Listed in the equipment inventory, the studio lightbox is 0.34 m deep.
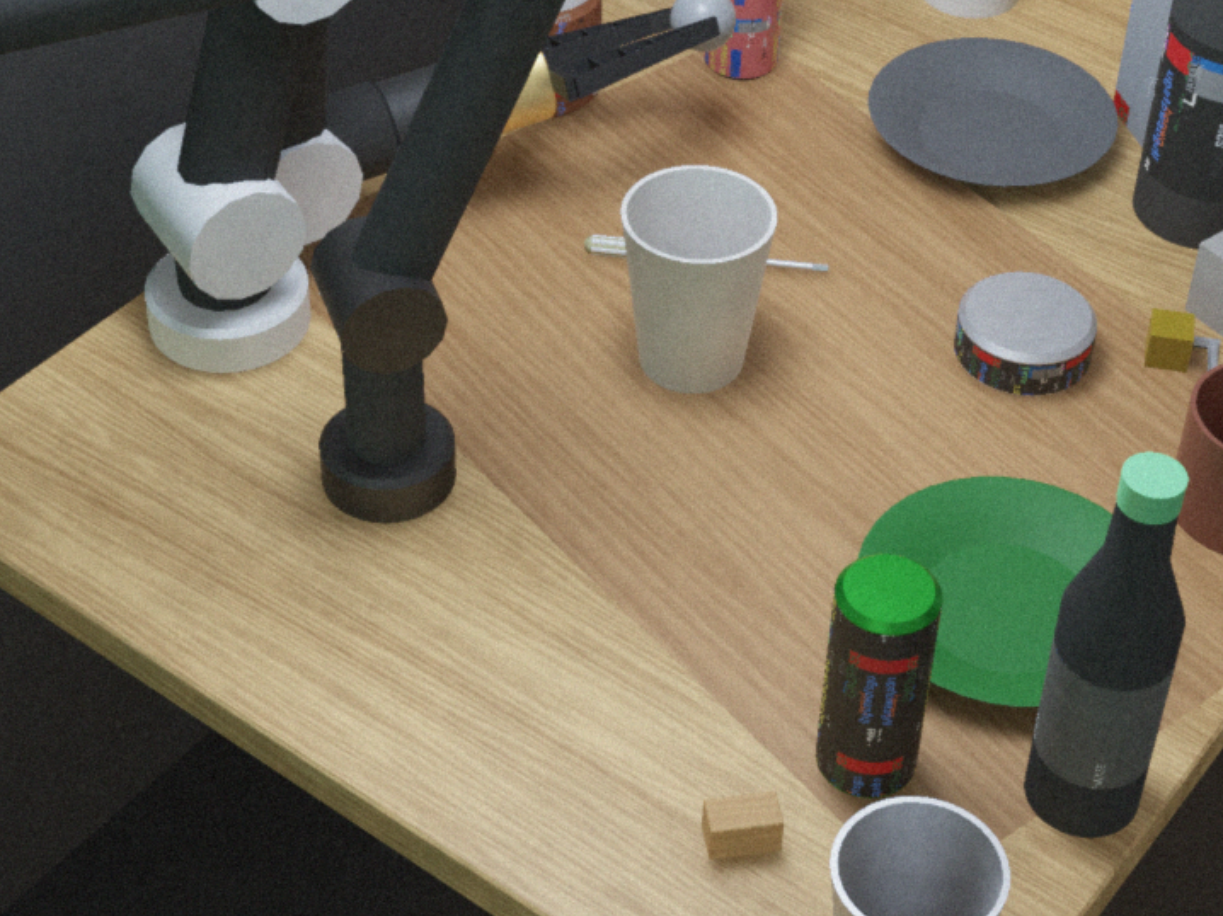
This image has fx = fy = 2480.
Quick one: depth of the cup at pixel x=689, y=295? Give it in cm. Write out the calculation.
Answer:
Physical span ≈ 13.6 cm
Edges: (699, 166), (699, 392)
Apparent span = 392 − 166 = 226 px
Distance from the camera = focal length × physical span ÷ apparent span = 2480 × 13.6 ÷ 226 = 149.2 cm
